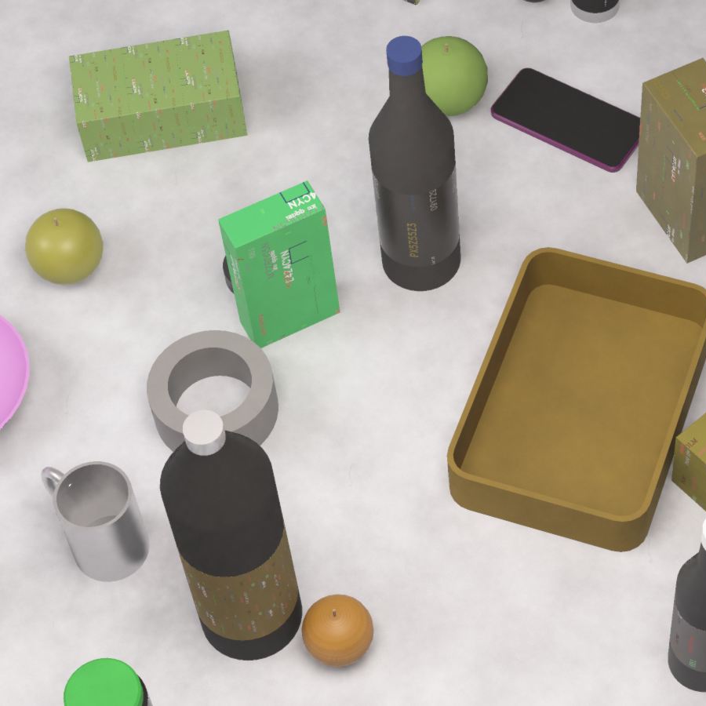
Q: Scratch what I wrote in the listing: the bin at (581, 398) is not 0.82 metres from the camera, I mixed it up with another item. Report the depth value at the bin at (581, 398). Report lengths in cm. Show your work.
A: Physical span ≈ 18.8 cm
Edges: (483, 364), (682, 430)
Span in pixels = sqrt((682 - 483)^2 + (430 - 364)^2) = 210 px
Focal length ≈ 2100 px
Distance from the camera = focal length * physical span / span in pixels = 2100 * 18.8 / 210 = 188.0 cm
